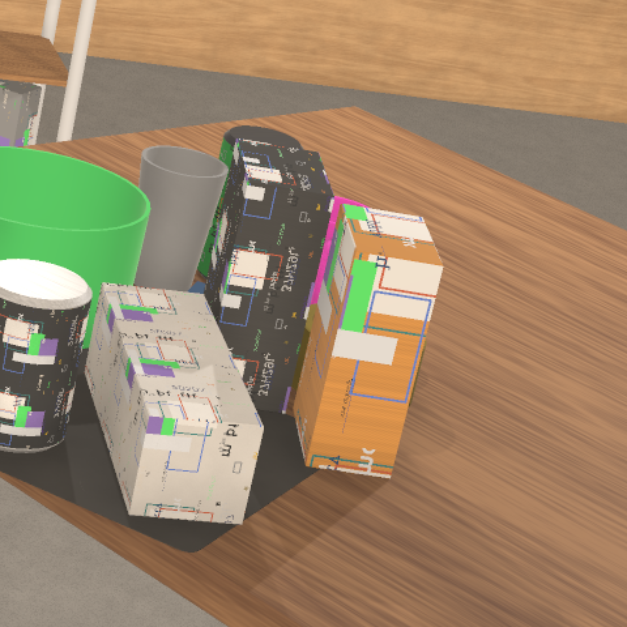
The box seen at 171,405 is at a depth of 1.47 metres.
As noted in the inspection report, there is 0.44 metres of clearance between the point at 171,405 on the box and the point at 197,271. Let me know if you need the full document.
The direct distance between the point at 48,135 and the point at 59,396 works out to 3.2 metres.
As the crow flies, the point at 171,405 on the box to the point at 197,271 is 0.44 metres.
